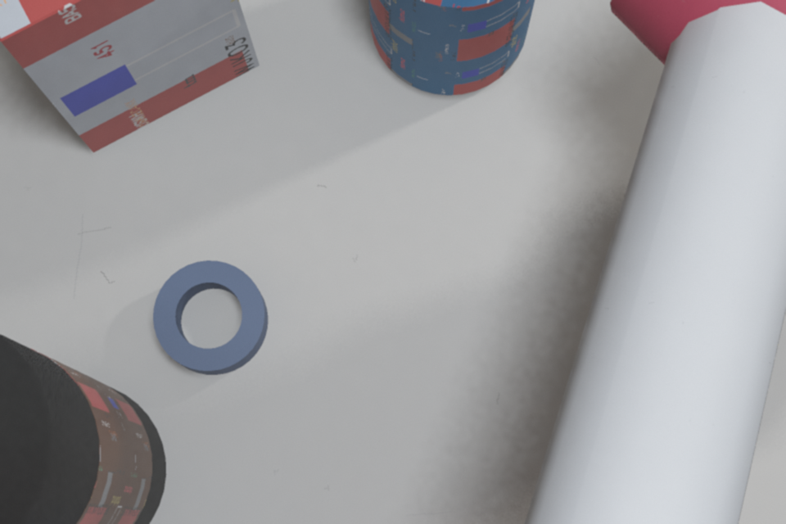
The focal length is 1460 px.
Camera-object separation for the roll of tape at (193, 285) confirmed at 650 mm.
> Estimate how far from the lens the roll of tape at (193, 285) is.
650 mm.
